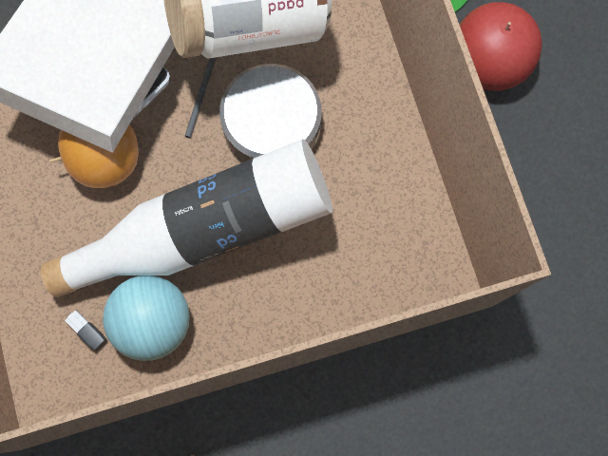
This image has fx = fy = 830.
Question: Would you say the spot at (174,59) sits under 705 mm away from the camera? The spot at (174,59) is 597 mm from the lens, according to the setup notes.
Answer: Yep

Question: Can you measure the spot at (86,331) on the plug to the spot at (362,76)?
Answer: 260 mm

